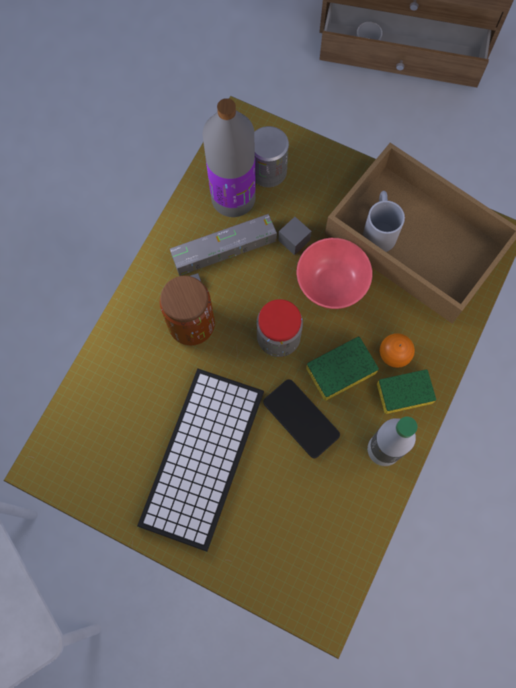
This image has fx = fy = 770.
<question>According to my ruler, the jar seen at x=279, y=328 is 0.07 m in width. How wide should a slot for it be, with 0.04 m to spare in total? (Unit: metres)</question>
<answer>Going by the figure you gave, it's 0.11 m.</answer>
